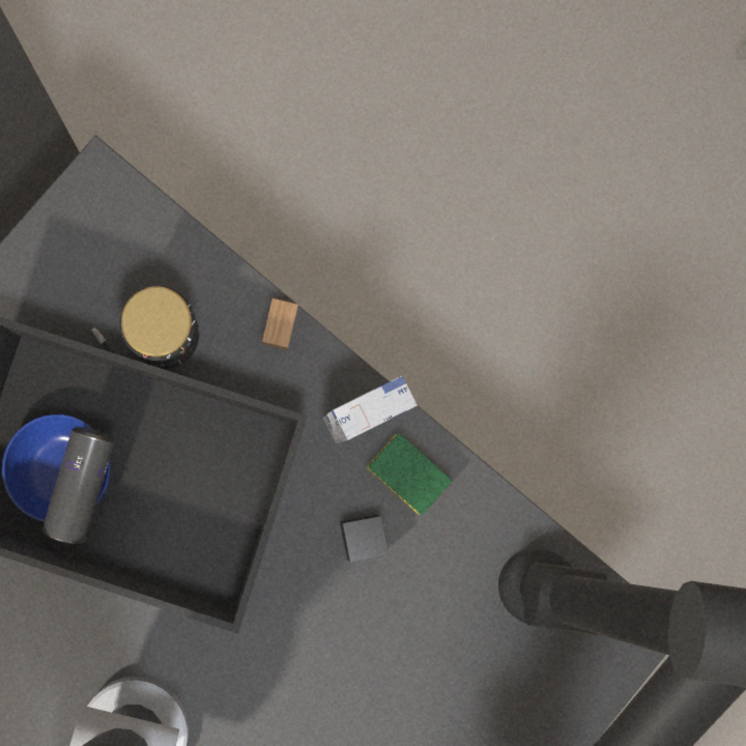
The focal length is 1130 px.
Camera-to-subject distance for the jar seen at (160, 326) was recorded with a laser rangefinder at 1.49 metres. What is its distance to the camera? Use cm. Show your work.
Depth = 149.0 cm (your figure)
There's nothing to calculate: the depth is 149.0 cm.
